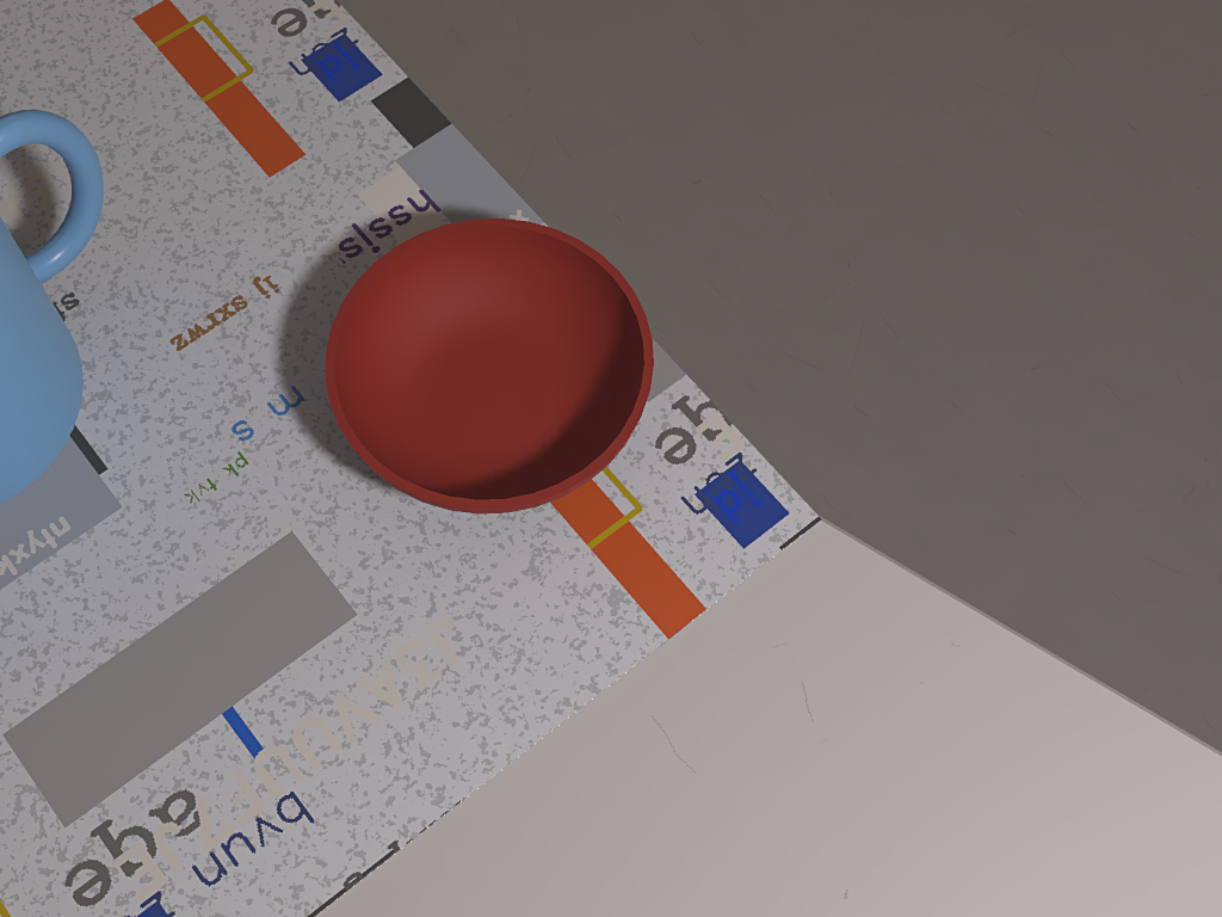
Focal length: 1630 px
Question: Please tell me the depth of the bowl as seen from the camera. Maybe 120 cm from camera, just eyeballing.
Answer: 53.7 cm.

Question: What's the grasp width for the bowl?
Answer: 10.2 cm.

